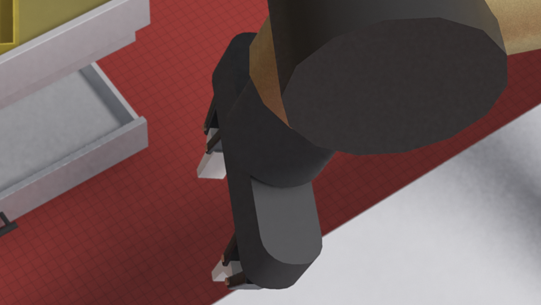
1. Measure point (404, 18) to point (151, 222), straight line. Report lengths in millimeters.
Roughly 1495 millimeters
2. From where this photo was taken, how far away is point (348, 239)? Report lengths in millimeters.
Roughly 1217 millimeters
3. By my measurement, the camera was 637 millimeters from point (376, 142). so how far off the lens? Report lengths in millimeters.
637 millimeters
